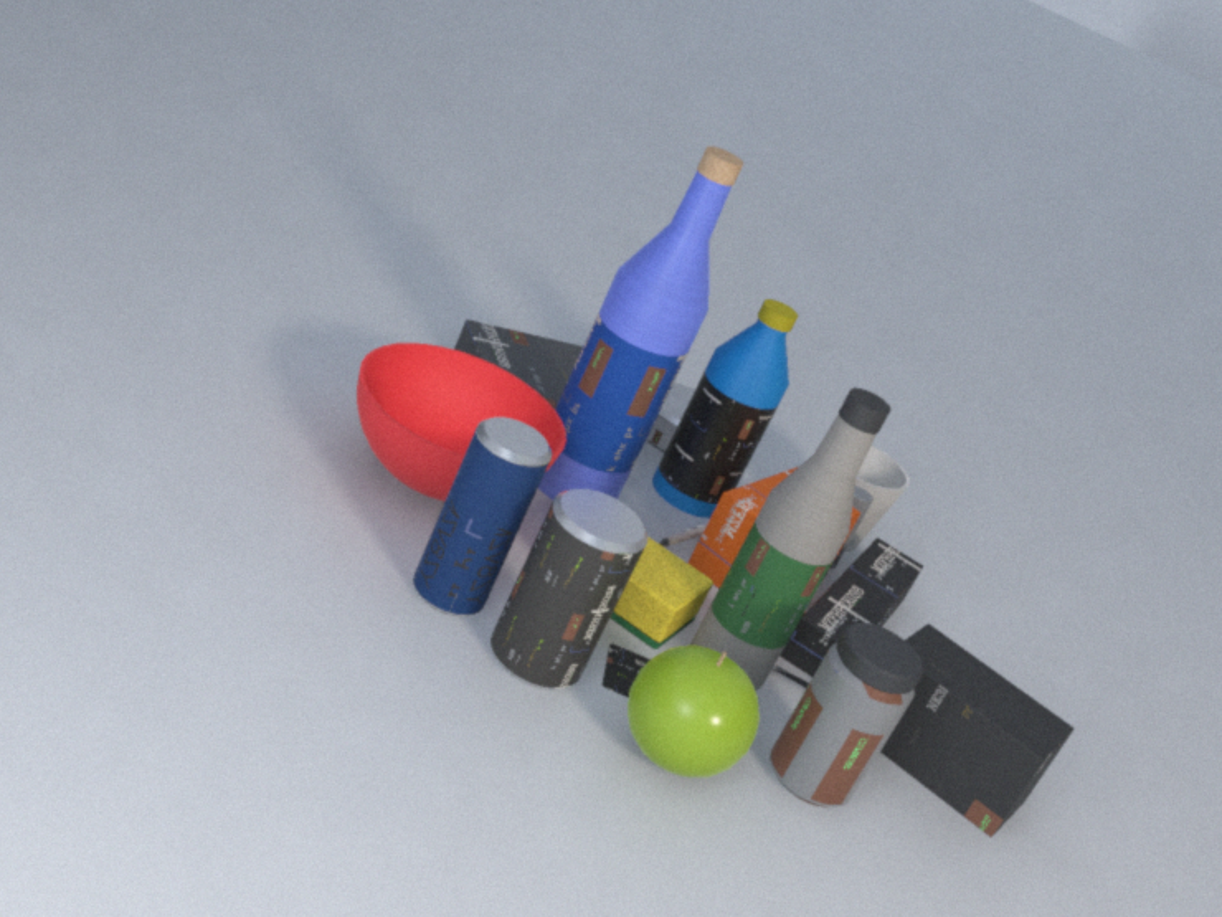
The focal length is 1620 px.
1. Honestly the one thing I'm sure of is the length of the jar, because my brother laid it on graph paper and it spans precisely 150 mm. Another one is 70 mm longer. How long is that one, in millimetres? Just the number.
220
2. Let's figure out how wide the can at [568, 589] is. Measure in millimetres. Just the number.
78
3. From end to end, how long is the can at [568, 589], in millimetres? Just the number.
161
